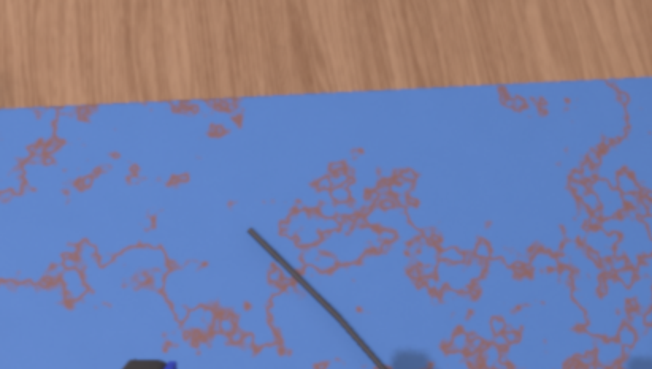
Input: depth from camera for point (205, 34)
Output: 1287 millimeters.
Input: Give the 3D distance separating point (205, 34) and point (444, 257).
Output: 1003 millimeters.
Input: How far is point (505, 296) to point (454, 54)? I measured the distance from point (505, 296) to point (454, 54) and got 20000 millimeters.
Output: I think there's been a mix-up: it looks like 1027 millimeters, not 20000 millimeters.
